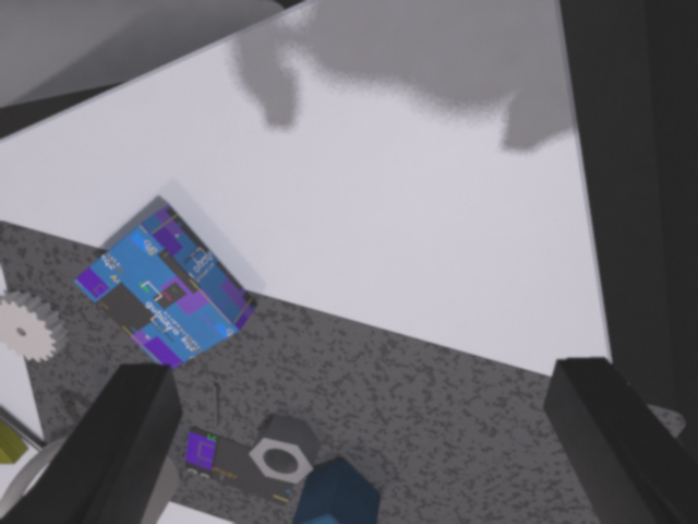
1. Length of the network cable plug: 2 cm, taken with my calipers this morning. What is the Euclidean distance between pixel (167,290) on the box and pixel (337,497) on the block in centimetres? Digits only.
17
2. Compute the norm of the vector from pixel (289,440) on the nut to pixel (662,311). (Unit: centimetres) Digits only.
107.6
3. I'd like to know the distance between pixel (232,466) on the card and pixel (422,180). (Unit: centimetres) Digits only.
26.7
